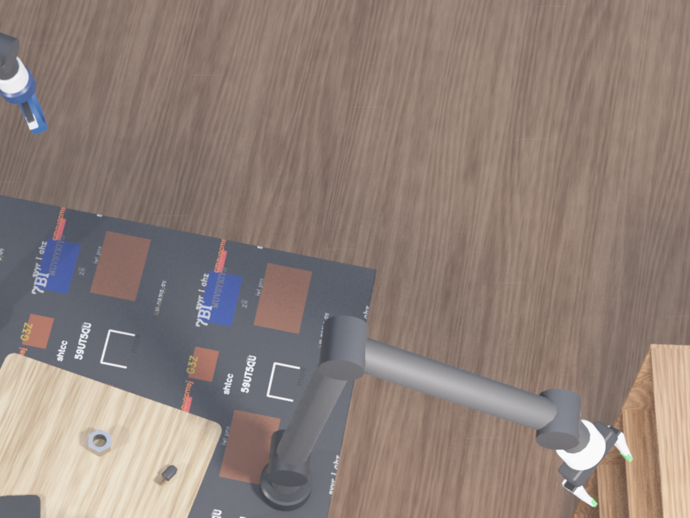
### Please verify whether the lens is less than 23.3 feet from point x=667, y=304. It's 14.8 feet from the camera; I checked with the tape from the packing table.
Yes.

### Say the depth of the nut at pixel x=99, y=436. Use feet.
11.3 feet.

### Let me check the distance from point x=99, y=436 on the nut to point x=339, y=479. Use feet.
3 feet.

